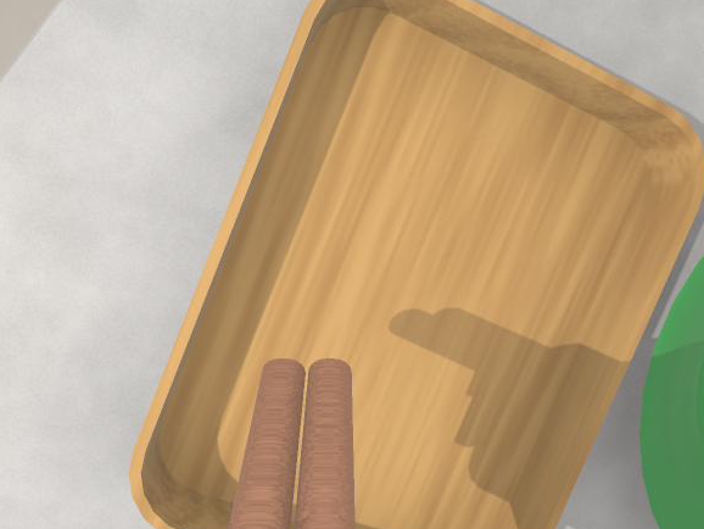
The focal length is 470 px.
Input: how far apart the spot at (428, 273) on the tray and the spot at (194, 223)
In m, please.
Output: 0.092
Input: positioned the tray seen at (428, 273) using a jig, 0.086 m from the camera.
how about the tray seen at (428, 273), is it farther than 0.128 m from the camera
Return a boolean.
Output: False
